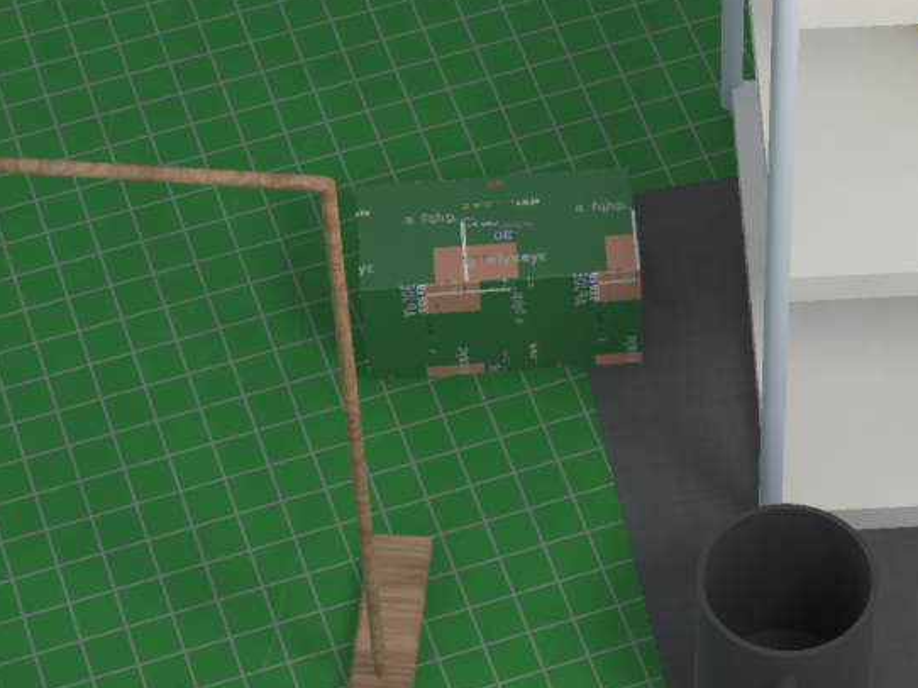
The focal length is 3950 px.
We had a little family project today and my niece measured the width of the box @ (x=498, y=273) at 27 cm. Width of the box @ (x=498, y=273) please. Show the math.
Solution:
Physical size ≈ 27.0 cm (your figure)
So the width is 27.0 cm.
